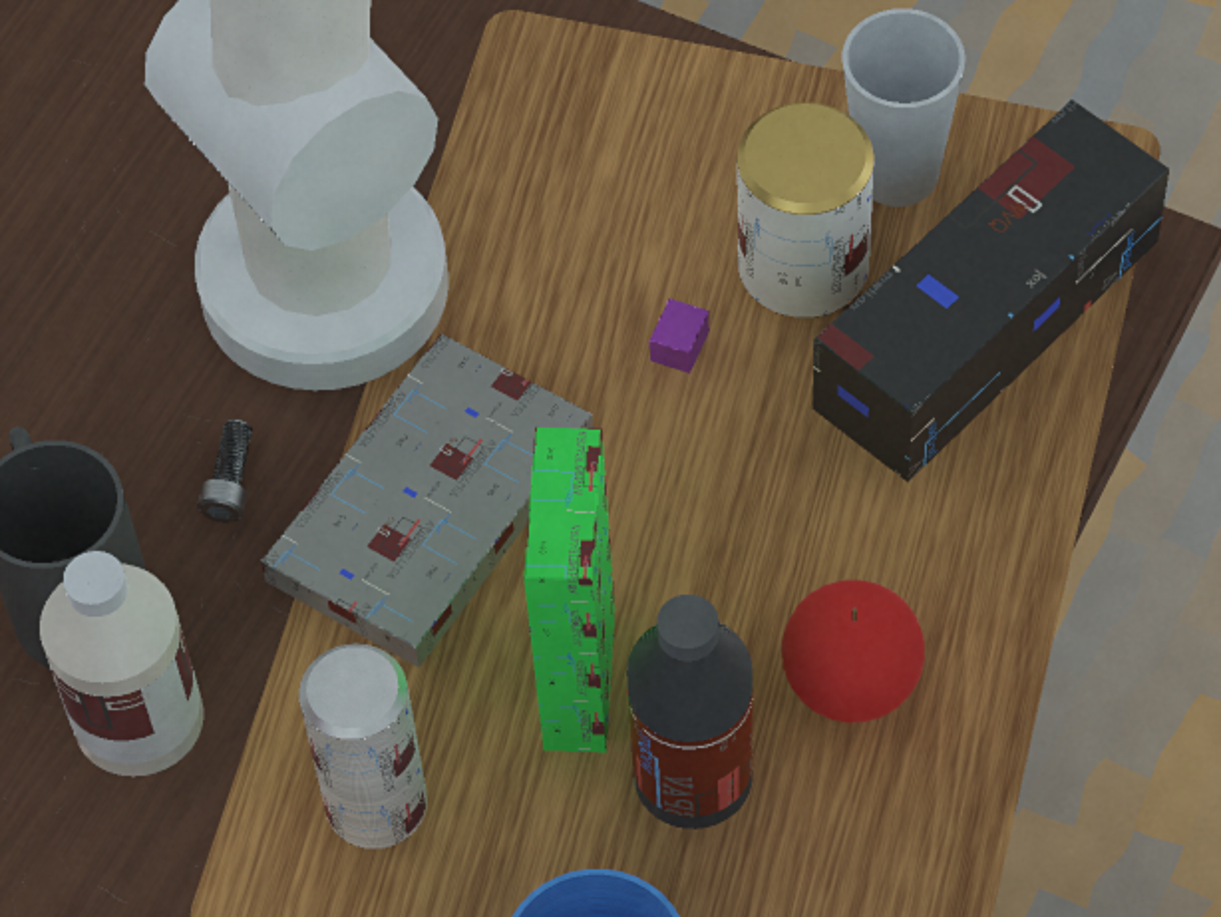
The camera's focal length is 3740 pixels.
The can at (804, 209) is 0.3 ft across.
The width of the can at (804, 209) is 0.3 ft.
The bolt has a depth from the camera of 8.5 ft.
